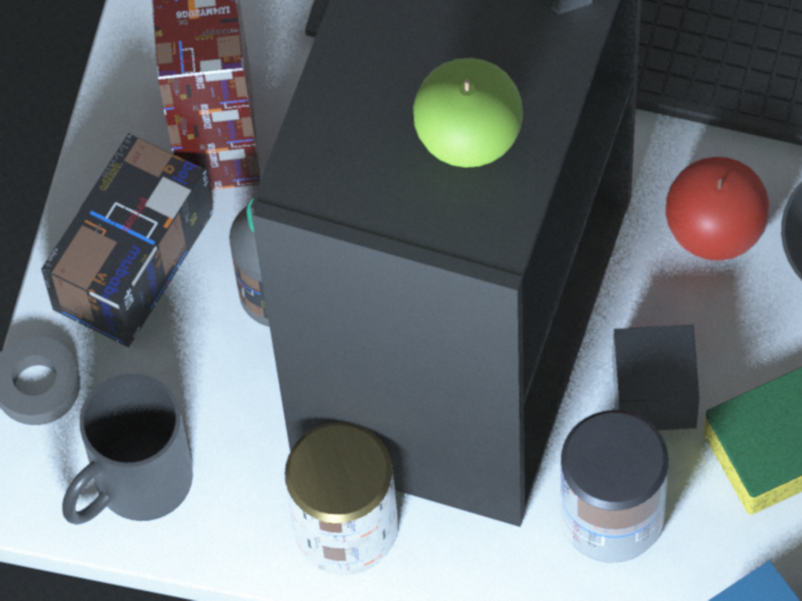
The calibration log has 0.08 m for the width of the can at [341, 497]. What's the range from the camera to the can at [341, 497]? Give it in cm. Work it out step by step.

Physical size = 8.0 cm (given)
Opposite edges: (289, 503), (395, 493)
Apparent size = sqrt((395 - 289)^2 + (503 - 493)^2) = 106 px
Focal length: about 3700 px
Distance from the camera = focal length * physical size / apparent size = 3700 * 8.0 / 106 = 279.2 cm
